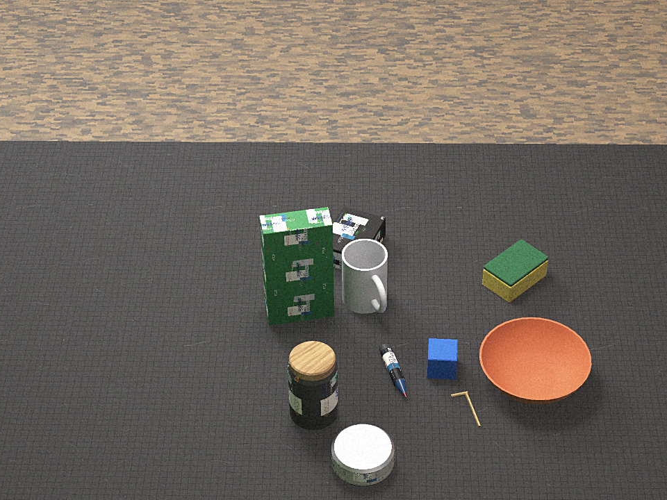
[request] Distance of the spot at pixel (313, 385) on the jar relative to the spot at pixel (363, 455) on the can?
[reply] About 0.11 m
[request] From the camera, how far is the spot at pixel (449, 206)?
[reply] About 2.42 m
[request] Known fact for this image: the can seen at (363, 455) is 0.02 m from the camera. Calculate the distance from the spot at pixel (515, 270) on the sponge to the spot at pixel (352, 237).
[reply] About 0.25 m
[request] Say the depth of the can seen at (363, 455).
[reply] 0.02 m can't be right. It looks like about 2.01 m.
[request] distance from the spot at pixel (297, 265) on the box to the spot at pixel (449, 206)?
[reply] About 0.37 m
